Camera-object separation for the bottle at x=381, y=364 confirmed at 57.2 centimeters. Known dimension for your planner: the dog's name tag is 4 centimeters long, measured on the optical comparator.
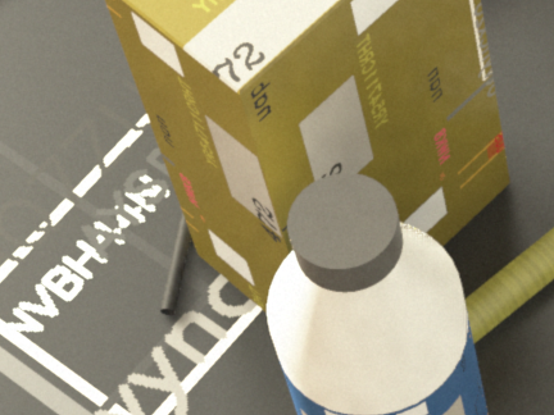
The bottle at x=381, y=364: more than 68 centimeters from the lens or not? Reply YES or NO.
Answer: NO
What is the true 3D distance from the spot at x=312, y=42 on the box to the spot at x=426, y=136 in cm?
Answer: 7.1 centimeters
